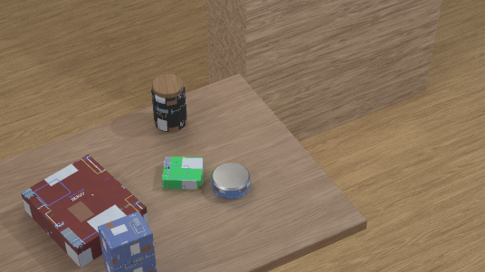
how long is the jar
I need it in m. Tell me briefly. Along its longest axis, the jar measures 0.13 m.
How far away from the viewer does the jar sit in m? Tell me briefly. The camera is separated from the jar by 2.14 m.
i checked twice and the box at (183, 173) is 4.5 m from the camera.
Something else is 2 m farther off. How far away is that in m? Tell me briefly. That would be 6.5 m.
